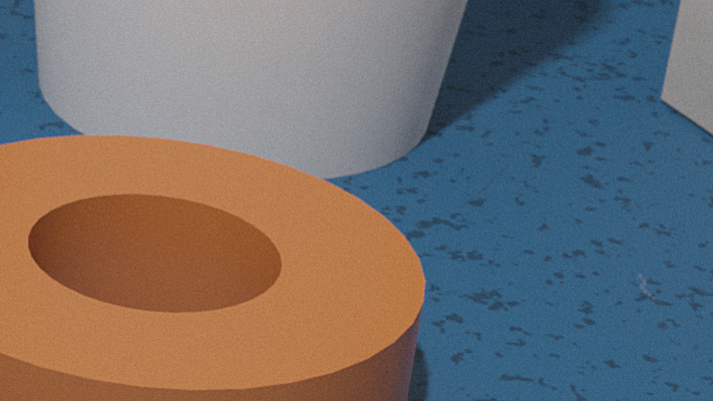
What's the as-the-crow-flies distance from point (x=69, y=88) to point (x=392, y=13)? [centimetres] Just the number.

5.2

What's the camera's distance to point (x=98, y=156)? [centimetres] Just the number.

34.3

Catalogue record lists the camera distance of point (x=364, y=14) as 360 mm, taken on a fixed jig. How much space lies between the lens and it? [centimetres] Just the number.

36

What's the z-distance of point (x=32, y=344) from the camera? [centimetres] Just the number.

28.2

